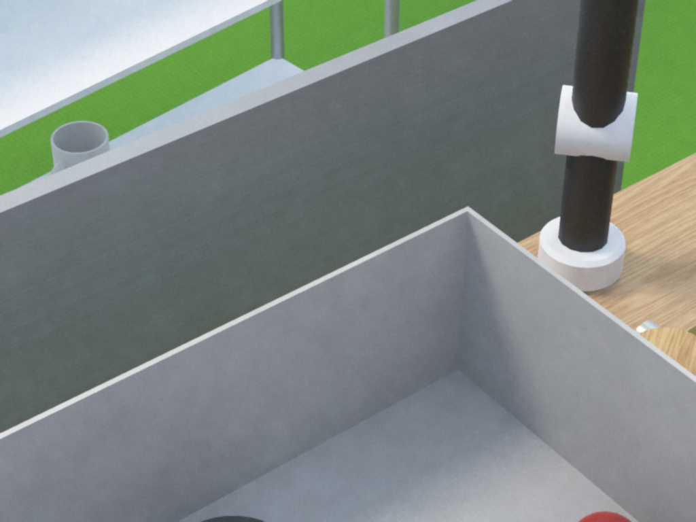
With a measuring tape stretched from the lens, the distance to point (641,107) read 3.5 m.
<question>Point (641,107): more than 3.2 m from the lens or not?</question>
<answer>yes</answer>
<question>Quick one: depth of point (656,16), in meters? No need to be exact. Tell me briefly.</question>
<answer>The depth is 3.8 m.</answer>
